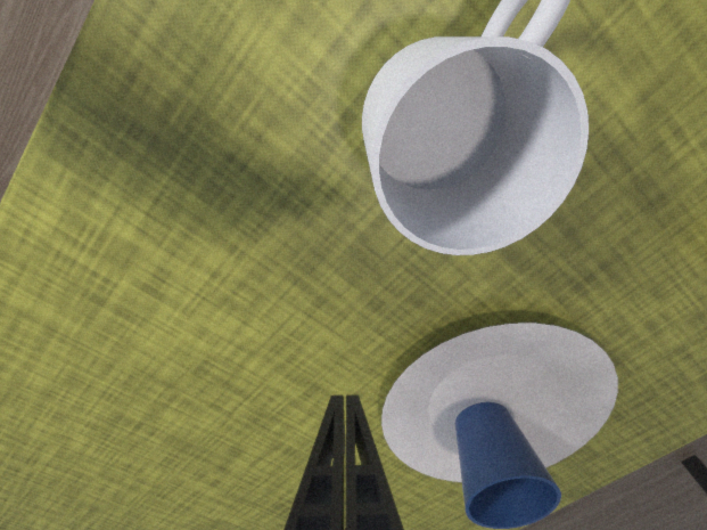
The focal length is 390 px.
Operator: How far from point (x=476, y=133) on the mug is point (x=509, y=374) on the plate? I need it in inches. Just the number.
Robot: 8.4
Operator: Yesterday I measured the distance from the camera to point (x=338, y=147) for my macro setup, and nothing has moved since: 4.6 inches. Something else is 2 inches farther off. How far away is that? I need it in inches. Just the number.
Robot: 6.6
